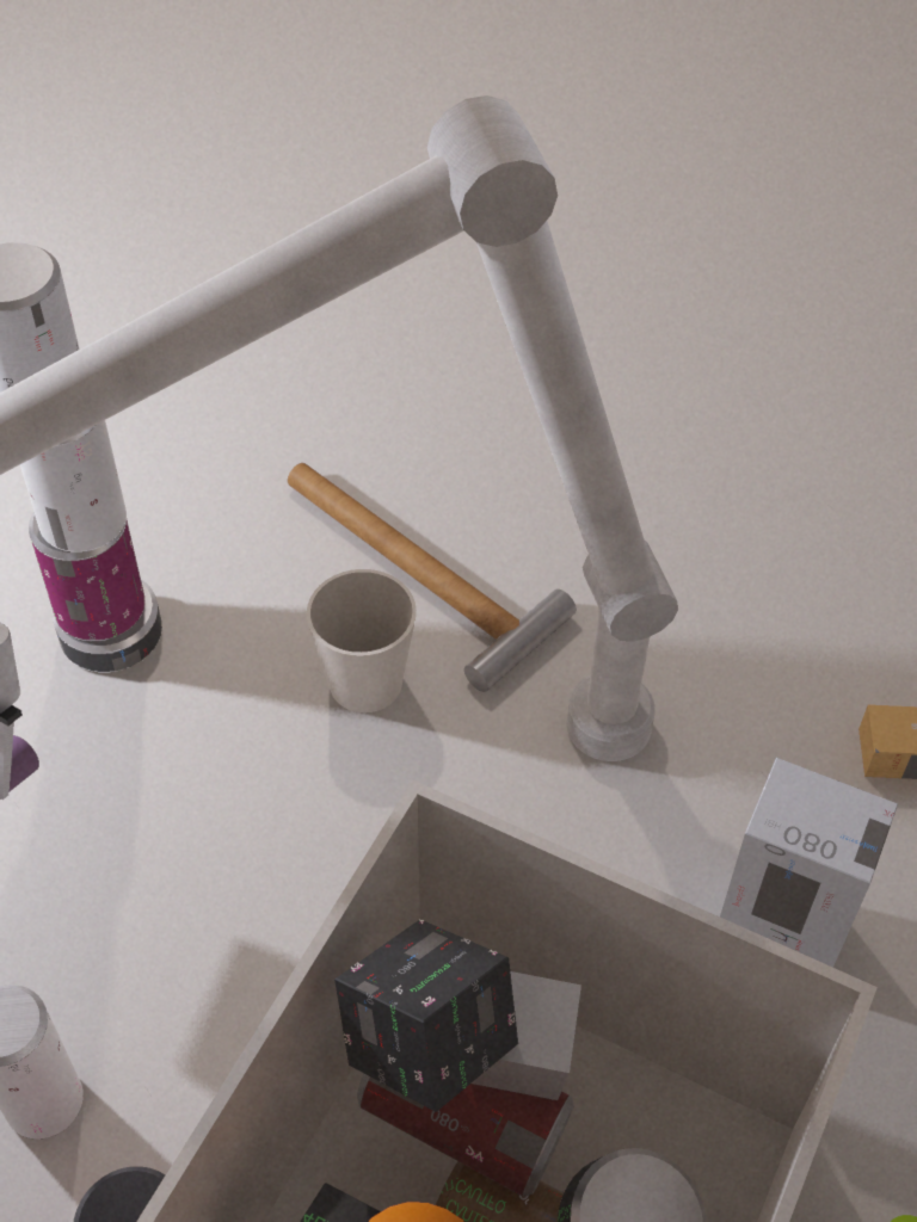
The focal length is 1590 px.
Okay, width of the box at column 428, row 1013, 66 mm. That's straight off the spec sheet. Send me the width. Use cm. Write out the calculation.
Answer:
True size ≈ 6.6 cm (from the question)
There's nothing to calculate: the width is 6.6 cm.
